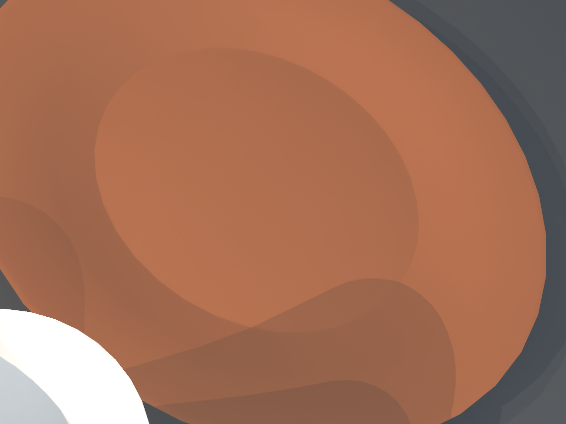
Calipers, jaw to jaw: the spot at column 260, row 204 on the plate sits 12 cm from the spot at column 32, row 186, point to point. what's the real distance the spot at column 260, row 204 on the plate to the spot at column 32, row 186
12 cm.
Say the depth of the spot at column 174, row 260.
45.9 cm.
